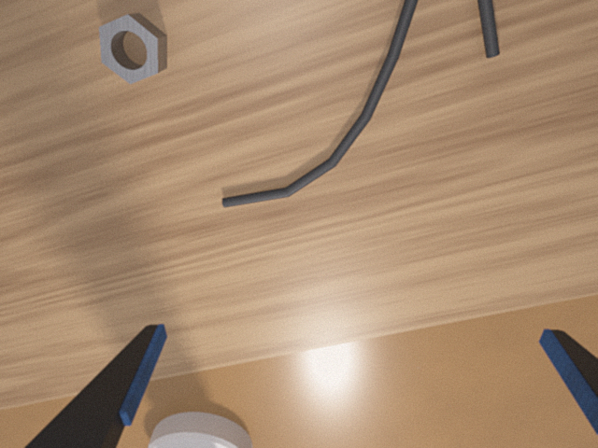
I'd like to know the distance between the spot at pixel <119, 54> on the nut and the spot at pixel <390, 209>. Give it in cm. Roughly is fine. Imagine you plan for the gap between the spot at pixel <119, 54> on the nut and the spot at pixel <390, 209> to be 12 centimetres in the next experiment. Around 16 centimetres.
